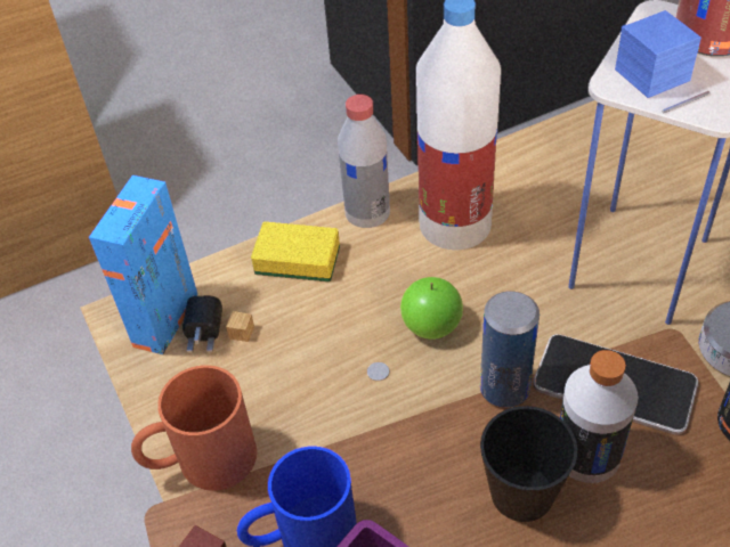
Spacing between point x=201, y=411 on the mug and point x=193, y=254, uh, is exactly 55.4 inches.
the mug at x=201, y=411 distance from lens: 48 inches
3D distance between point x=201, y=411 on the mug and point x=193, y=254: 55.4 inches
